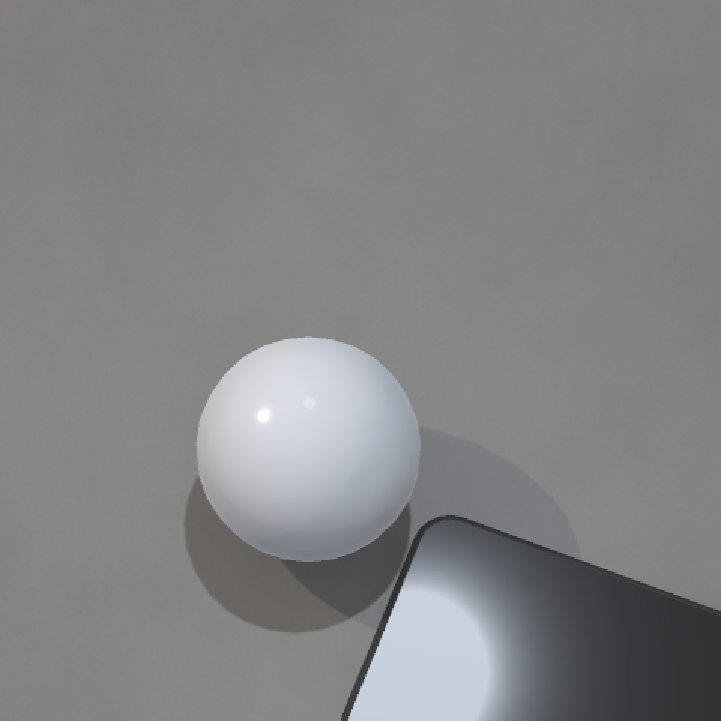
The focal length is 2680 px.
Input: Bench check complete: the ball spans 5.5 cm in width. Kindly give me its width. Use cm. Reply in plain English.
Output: Using the given value, 5.5 cm.
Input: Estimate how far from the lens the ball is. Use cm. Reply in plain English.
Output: The camera is 64.5 cm from the ball.
